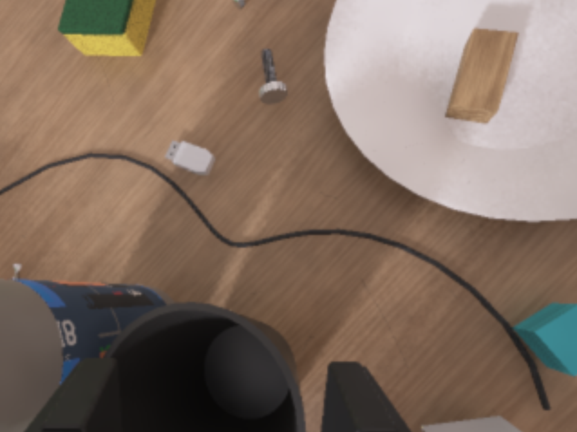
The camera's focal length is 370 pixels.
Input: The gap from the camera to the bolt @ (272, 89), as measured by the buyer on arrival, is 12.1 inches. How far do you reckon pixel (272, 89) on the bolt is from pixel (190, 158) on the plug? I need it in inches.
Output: 3.5 inches
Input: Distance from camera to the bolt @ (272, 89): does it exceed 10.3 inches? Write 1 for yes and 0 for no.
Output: 1
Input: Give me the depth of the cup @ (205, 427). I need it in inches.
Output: 9.7 inches
